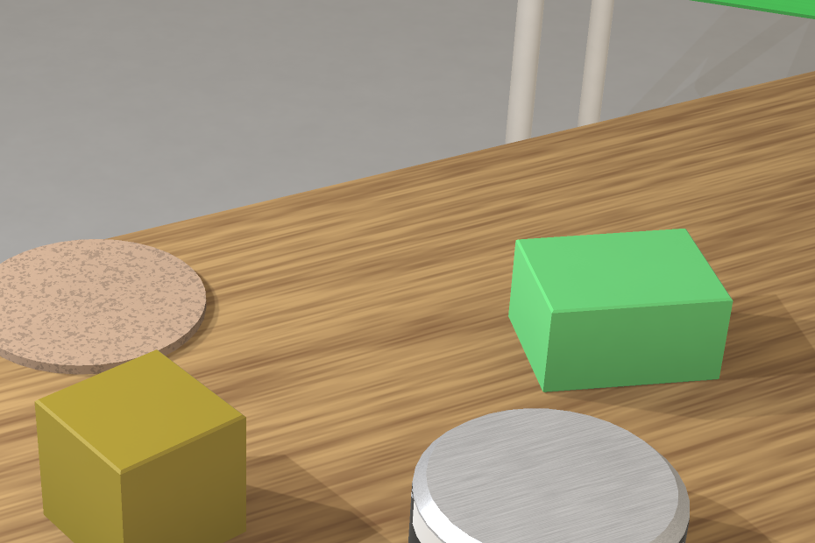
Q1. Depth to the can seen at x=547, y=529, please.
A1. It's roughly 21.3 in from the lens.

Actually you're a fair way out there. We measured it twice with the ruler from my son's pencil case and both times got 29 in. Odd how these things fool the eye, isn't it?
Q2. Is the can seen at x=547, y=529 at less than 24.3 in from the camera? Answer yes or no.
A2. No.

